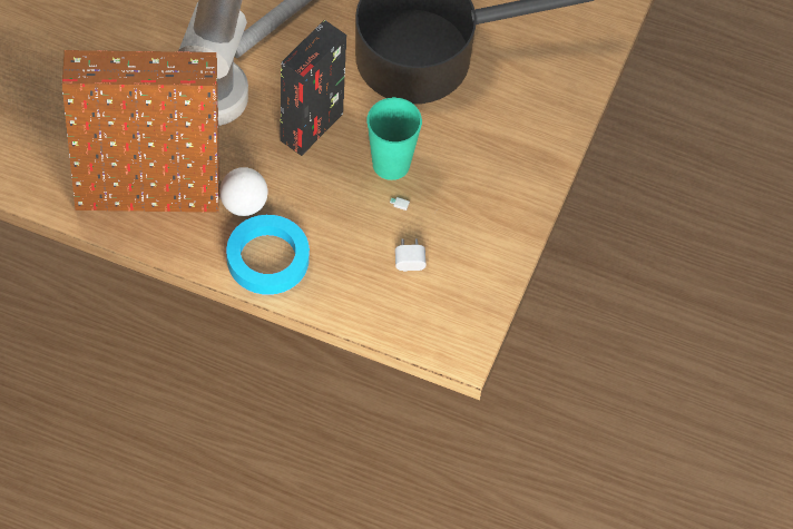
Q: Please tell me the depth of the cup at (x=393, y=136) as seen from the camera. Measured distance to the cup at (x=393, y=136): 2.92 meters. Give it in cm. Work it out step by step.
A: Distance = 292.0 cm (as stated)
Answer: 292.0 cm
